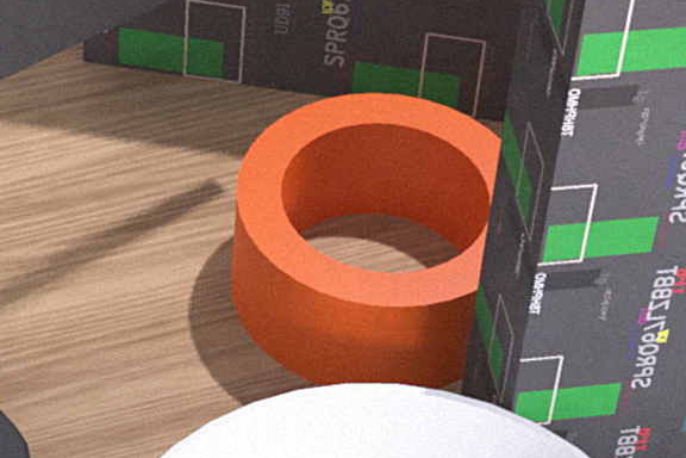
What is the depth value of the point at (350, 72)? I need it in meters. 1.058 metres
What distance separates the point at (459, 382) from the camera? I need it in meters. 0.97 metres
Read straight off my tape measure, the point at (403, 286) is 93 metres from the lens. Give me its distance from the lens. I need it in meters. Roughly 0.935 metres. The 93 metres figure must have the wrong number or unit.
